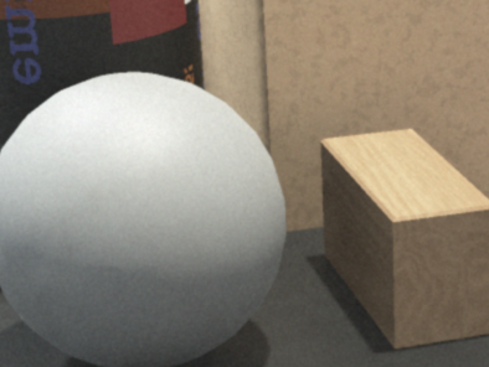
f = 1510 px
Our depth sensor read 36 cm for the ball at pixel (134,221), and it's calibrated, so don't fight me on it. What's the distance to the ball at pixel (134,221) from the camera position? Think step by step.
Distance = 36.0 cm (your figure)
There's nothing to calculate: the depth is 36.0 cm.
